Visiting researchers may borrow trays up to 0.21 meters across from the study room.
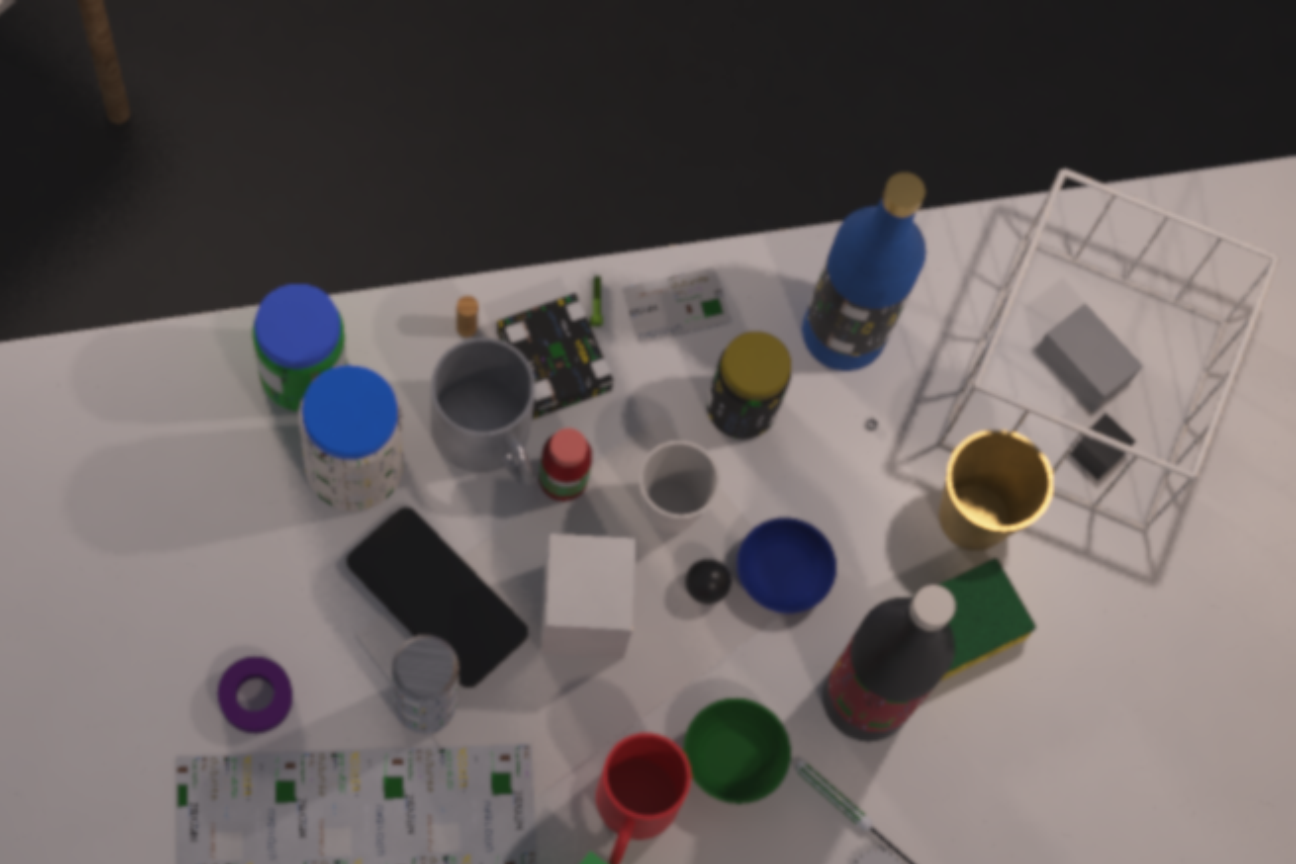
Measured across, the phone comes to 0.07 meters.
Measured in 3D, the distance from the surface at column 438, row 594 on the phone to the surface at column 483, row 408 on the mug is 0.17 meters.
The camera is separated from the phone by 2.18 meters.
